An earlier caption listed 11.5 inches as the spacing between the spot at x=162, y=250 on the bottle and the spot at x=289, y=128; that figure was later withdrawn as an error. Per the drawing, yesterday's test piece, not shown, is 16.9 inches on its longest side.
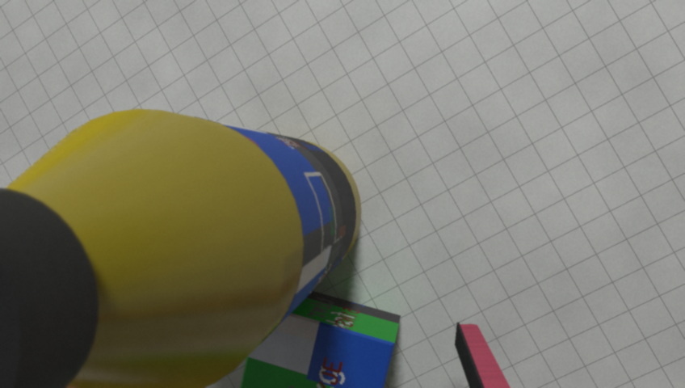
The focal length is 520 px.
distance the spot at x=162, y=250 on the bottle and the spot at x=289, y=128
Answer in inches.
5.4 inches

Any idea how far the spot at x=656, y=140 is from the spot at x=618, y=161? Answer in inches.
0.6 inches

